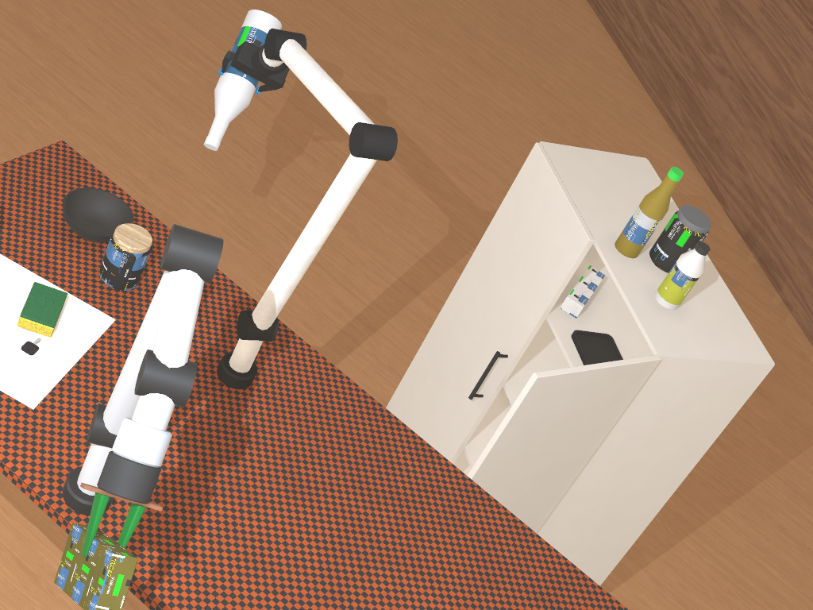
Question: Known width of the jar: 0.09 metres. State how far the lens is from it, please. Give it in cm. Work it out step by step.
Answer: Real size = 9.0 cm (as stated)
Edge pixels: (107, 249), (145, 264)
Size in pixels = sqrt((145 - 107)**2 + (264 - 249)**2) = 41 px
Focal length ~ 1420 px
Distance = focal length * real size / size in pixels = 1420 * 9.0 / 41 = 311.7 cm
